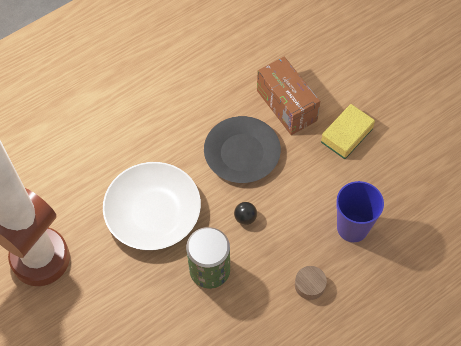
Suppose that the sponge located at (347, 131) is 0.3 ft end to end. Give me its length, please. 0.3 ft
